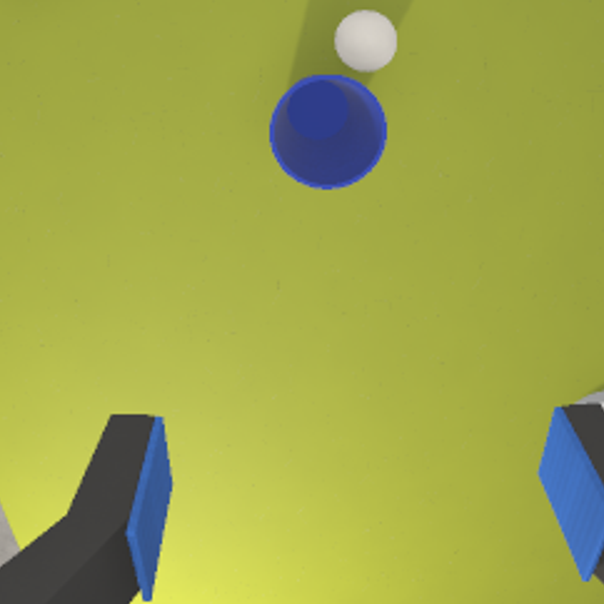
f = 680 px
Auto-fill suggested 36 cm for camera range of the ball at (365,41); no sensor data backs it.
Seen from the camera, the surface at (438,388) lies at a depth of 59 cm.
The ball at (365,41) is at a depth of 42 cm.
